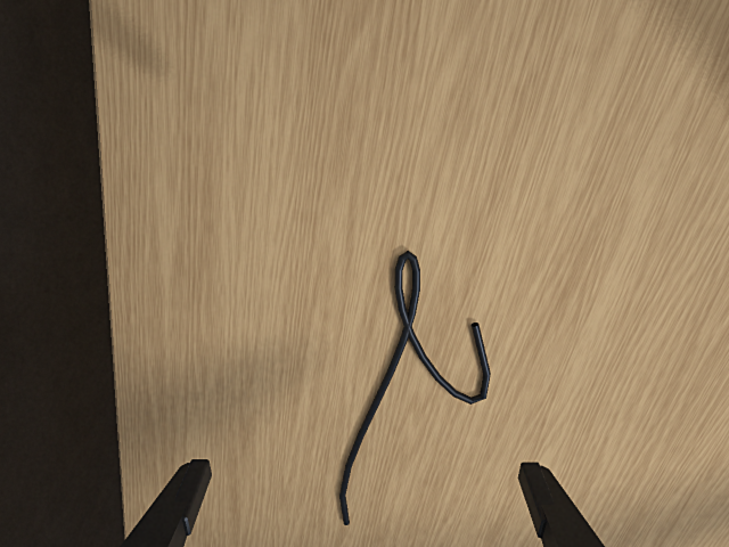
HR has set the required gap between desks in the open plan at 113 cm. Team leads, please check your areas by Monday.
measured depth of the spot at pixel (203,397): 29 cm
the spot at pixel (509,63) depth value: 21 cm
